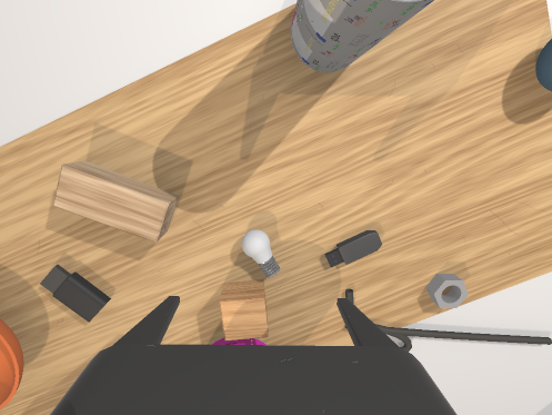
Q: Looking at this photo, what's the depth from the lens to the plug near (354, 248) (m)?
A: 0.258
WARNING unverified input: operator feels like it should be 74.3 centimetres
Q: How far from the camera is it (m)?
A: 0.258
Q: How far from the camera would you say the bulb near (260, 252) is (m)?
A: 0.241
